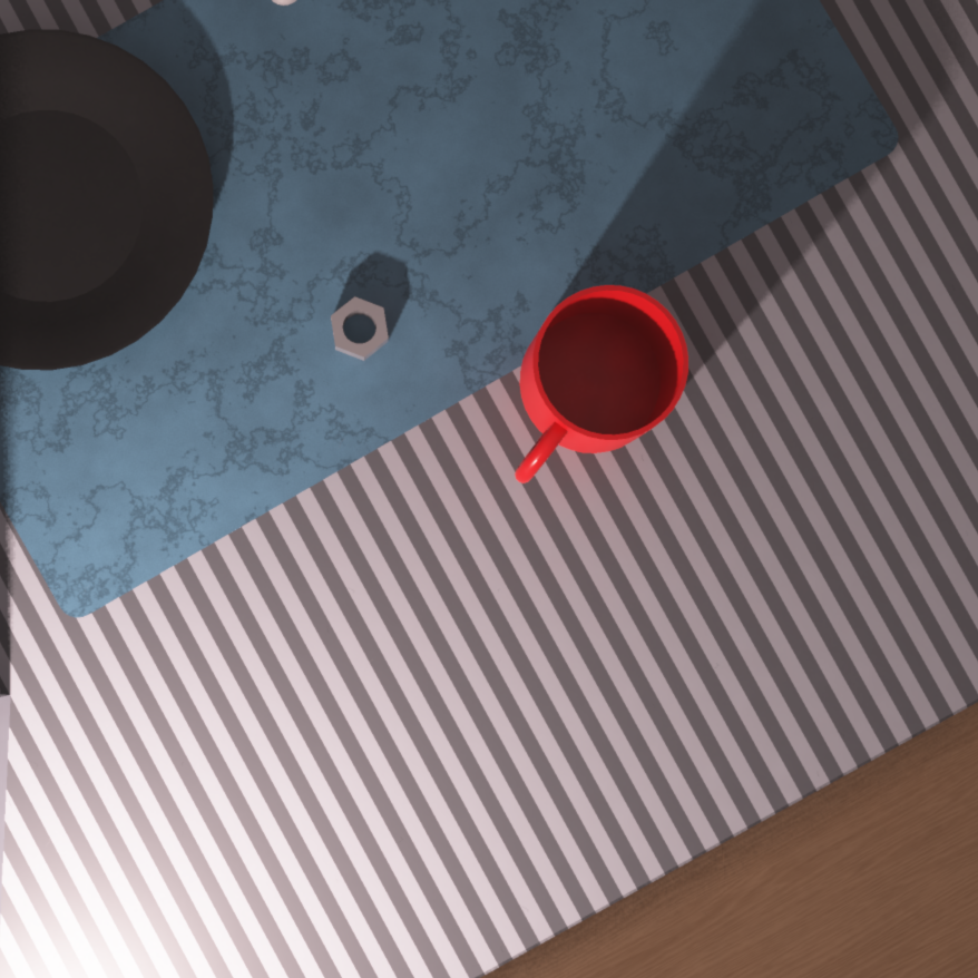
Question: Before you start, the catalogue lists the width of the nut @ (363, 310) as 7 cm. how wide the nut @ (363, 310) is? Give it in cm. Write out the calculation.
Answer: Real size = 7.0 cm (given)
So the width is 7.0 cm.
